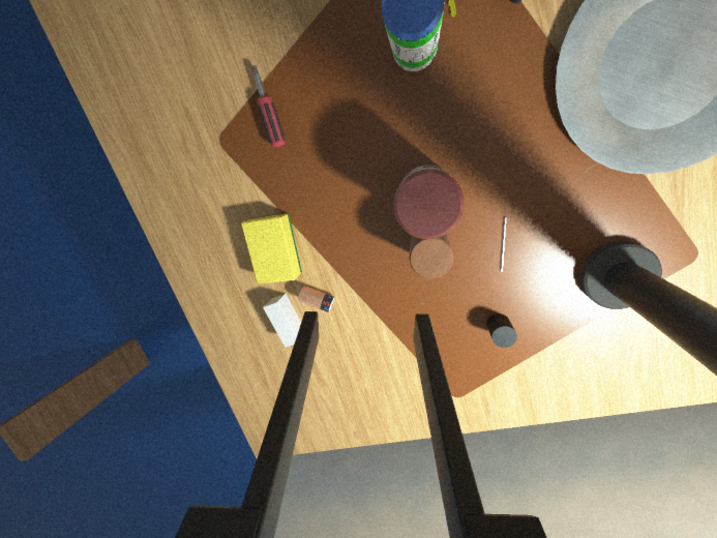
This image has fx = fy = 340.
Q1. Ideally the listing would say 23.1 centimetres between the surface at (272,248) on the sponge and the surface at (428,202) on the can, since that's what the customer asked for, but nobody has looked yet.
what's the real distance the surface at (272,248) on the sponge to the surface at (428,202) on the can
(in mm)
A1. about 239 millimetres

